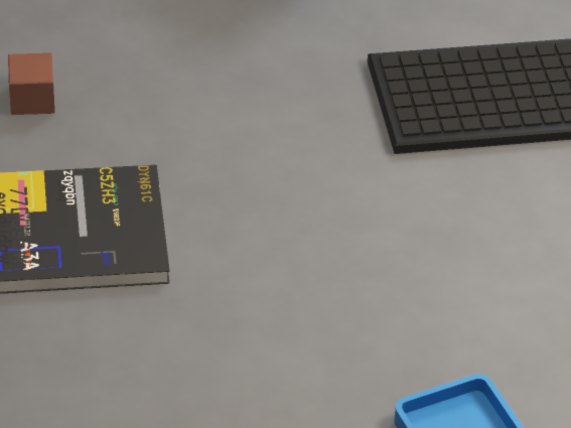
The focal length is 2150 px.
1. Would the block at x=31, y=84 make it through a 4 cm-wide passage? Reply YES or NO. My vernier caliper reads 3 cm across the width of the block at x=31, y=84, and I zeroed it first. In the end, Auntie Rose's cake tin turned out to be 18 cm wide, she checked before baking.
YES
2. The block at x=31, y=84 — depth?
150 cm
